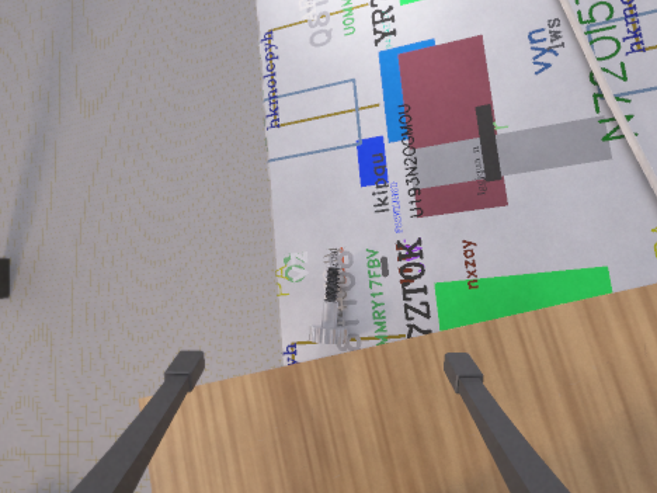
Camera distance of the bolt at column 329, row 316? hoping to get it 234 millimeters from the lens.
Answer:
207 millimeters.
